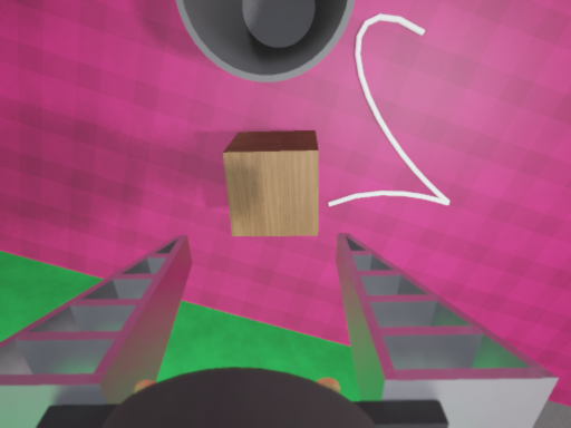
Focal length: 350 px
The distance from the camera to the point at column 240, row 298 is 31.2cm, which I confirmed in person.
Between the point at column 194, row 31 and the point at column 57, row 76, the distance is 15.4cm.
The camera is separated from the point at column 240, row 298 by 31.2cm.
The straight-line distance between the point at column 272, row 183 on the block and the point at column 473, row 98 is 14.6cm.
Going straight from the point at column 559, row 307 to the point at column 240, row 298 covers 27.3cm.
